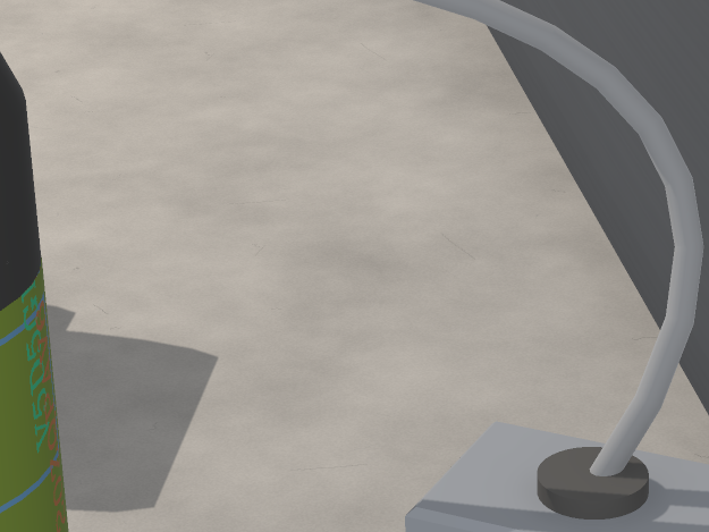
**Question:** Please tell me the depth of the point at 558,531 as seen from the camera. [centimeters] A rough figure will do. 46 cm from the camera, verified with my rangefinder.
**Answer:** 46 cm.

